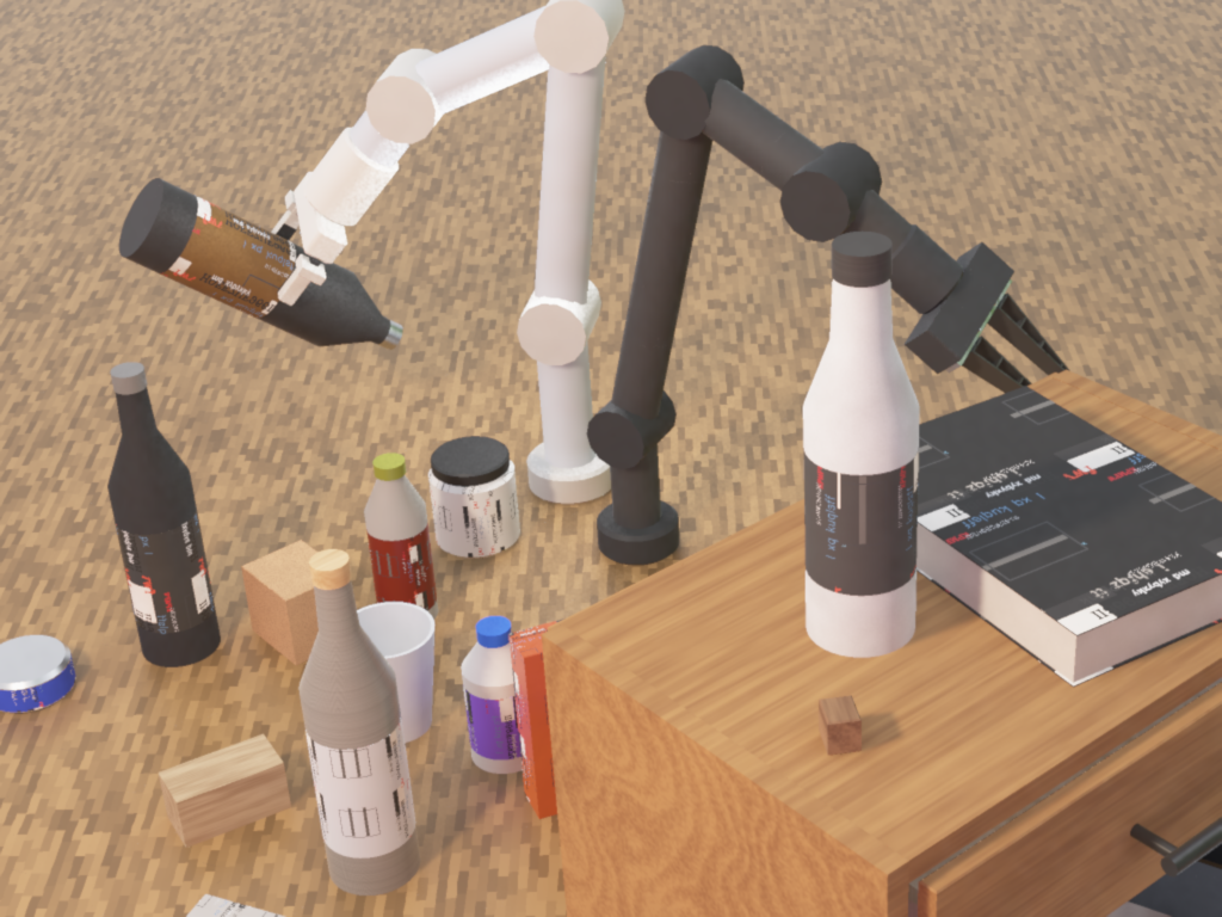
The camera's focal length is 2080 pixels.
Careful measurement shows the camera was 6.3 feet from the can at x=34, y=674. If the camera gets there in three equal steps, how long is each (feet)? It works out to 2.1 feet.
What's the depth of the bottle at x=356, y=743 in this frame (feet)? The depth is 5.3 feet.
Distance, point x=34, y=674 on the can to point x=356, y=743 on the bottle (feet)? 1.5 feet
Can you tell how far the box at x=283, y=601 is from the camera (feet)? That's 6.3 feet.
